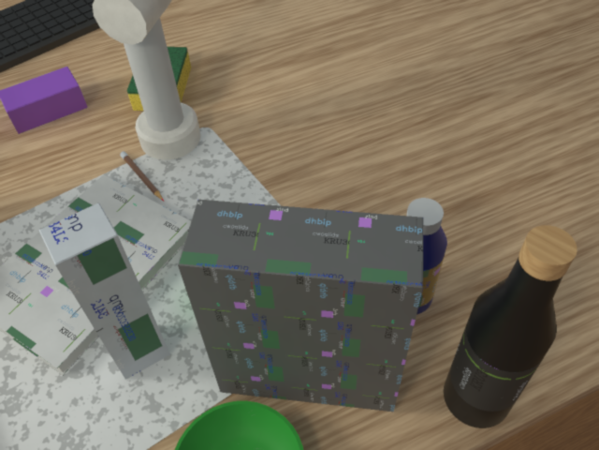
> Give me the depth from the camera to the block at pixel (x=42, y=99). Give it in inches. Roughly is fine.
Approximately 30 inches.
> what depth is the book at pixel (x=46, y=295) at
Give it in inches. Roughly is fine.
Approximately 24 inches.
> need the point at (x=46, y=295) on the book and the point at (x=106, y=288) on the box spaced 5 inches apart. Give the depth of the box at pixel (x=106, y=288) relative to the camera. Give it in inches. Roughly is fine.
Approximately 18 inches.
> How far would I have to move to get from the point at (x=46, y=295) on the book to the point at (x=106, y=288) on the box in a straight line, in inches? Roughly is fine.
Approximately 7 inches.
